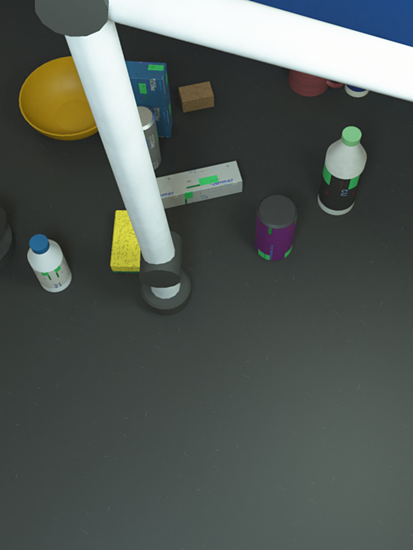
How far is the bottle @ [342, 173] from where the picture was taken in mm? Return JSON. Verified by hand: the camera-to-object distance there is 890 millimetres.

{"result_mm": 890}

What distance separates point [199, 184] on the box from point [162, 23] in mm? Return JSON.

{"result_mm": 484}

